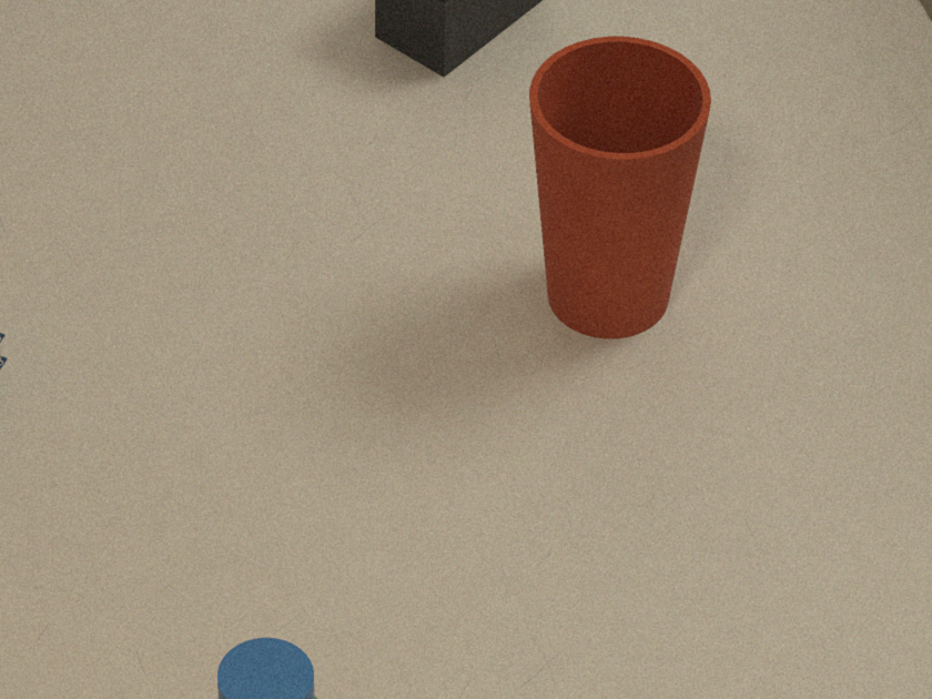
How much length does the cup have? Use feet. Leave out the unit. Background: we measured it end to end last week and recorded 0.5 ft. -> 0.5
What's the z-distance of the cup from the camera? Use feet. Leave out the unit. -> 6.3
